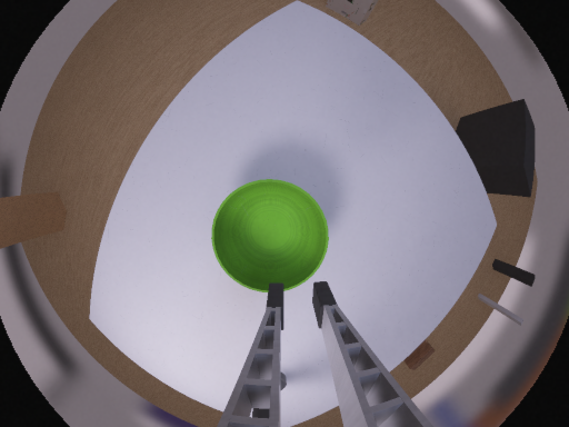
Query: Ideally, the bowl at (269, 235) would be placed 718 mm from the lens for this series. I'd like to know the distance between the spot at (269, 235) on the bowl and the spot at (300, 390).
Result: Around 413 mm, point to point.
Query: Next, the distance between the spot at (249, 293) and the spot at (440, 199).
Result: I get 376 mm.
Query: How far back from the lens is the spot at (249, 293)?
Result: Around 270 mm.
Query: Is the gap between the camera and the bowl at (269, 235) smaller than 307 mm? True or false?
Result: true
